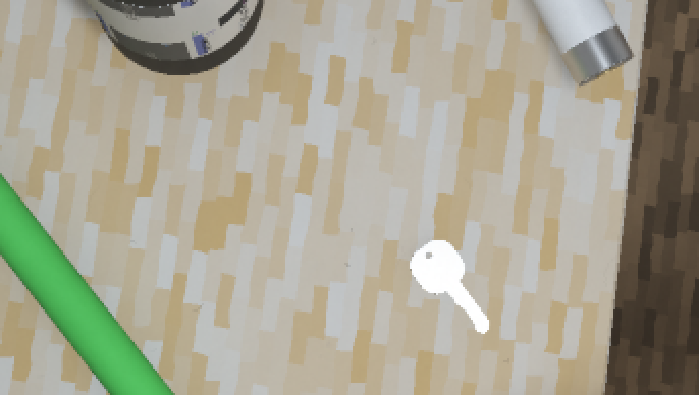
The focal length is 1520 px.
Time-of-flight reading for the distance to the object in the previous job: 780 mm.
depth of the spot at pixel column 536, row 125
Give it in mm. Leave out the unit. 792
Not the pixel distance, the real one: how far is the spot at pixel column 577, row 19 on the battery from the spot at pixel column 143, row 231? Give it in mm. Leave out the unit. 246
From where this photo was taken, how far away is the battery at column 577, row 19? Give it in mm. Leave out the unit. 766
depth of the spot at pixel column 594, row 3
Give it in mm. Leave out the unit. 768
